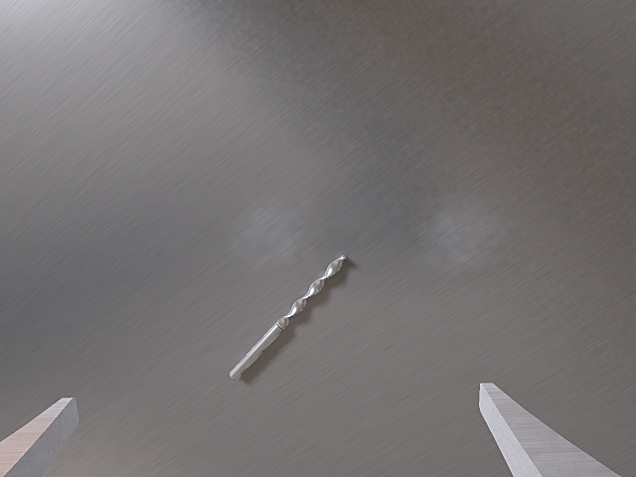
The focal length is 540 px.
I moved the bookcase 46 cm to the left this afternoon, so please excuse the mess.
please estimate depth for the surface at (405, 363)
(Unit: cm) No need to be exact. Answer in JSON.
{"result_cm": 18}
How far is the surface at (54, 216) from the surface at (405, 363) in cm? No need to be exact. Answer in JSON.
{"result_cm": 13}
